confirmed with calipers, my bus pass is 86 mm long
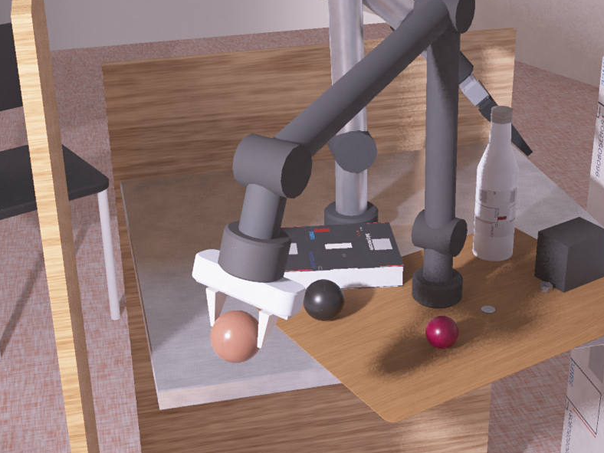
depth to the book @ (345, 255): 1541 mm
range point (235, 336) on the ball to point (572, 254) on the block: 611 mm
